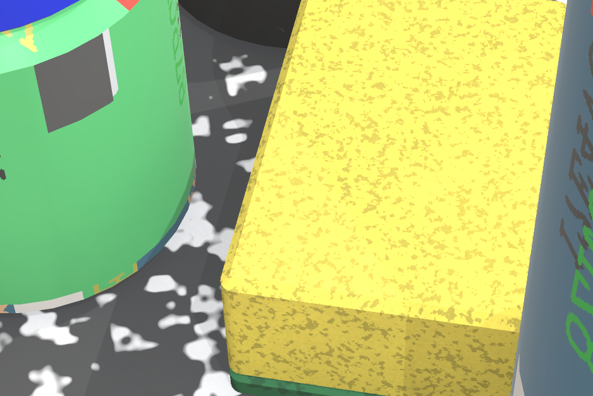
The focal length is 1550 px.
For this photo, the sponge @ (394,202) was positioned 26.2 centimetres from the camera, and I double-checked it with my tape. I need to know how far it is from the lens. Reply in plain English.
It's 26.2 centimetres, as stated.
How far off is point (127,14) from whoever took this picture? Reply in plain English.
That's 24.7 centimetres.
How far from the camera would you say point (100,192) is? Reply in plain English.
The depth is 26.7 centimetres.
